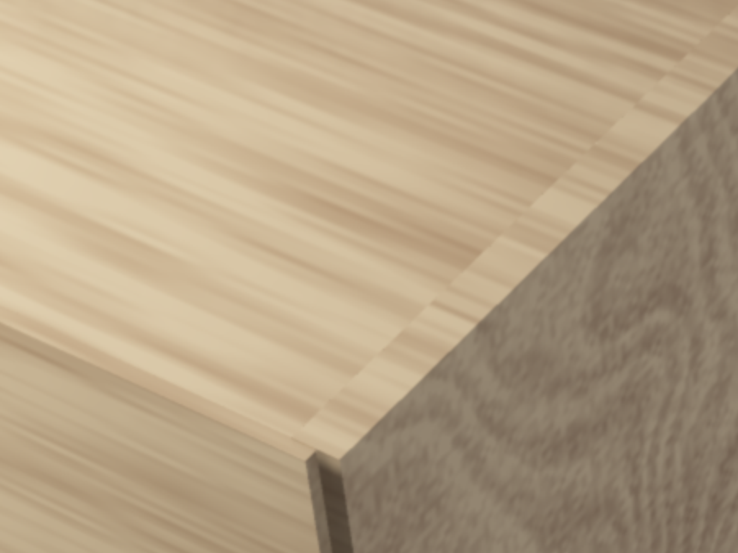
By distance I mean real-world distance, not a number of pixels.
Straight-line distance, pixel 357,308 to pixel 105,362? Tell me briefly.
About 0.05 m, straight-line.

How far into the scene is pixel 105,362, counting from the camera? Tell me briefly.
0.88 m.

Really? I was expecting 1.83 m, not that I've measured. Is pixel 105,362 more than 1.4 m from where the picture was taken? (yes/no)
no

